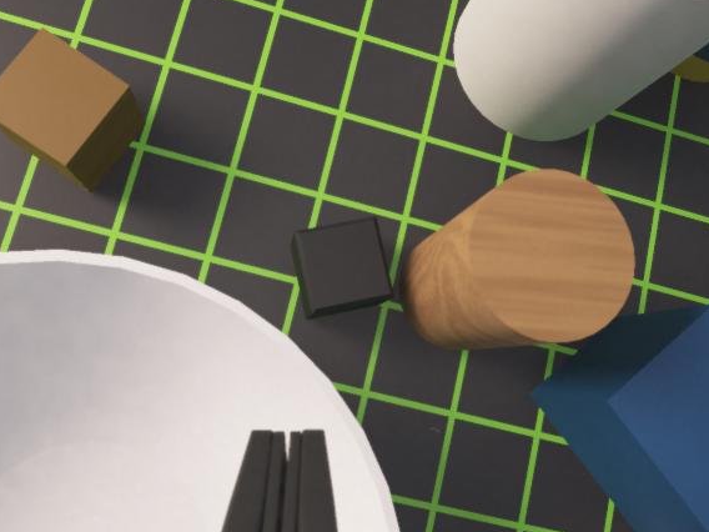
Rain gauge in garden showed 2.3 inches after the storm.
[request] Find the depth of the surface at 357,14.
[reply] 10.1 inches.
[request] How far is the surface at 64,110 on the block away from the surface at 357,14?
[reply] 4.7 inches.
